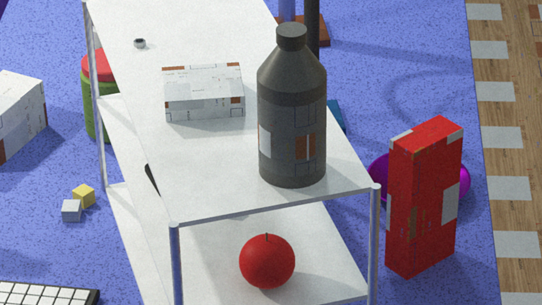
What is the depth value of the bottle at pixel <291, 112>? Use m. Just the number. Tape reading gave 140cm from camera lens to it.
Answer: 1.4
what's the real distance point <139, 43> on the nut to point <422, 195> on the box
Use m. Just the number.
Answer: 0.39
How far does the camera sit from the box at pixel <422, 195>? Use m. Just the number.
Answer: 1.73
